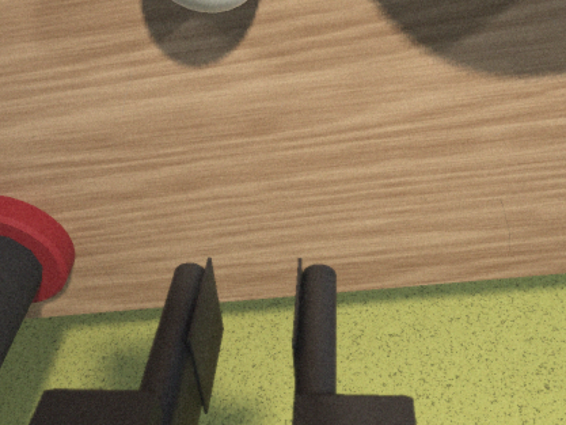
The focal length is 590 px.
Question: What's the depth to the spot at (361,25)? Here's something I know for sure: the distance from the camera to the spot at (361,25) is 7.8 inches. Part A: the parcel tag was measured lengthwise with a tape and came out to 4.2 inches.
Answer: 7.8 inches.

